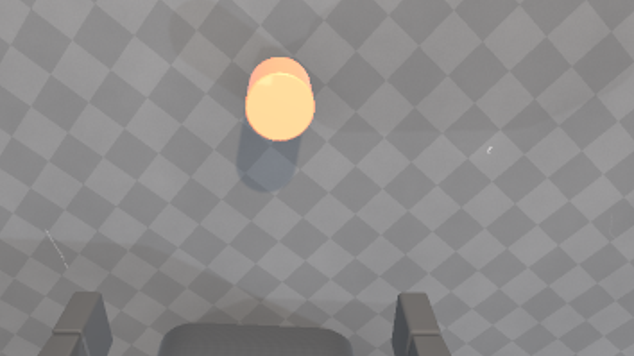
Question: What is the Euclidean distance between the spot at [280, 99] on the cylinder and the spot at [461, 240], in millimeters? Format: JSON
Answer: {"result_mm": 117}

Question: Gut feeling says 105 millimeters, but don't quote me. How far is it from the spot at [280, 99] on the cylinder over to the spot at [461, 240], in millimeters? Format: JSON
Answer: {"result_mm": 117}

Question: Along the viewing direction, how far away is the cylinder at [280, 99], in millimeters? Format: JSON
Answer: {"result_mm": 179}

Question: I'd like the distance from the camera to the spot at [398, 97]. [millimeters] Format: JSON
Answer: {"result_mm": 210}

